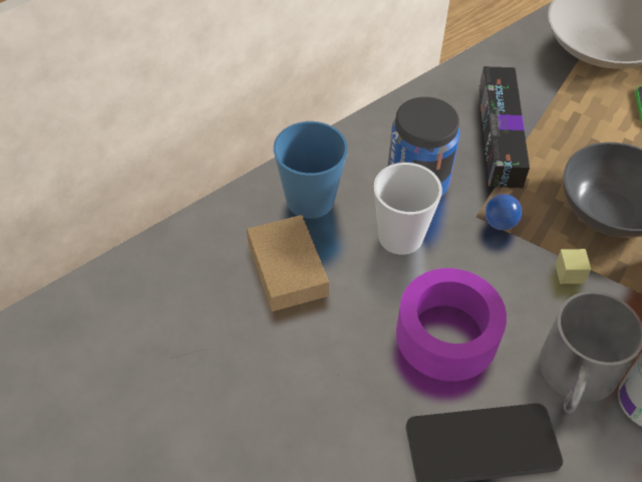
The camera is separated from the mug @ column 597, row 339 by 0.87m.
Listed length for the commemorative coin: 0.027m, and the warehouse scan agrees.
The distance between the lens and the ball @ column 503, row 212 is 0.93m.
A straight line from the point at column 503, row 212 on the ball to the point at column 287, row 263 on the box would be 0.26m long.
